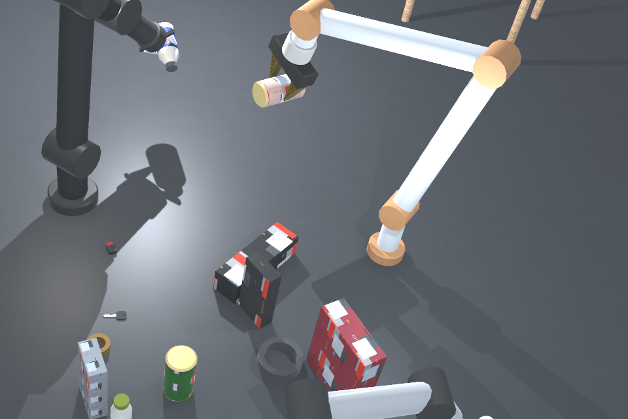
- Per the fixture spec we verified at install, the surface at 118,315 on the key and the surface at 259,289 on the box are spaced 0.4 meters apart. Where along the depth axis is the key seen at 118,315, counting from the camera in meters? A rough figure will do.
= 2.4
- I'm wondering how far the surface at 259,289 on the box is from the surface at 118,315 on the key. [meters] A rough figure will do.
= 0.4
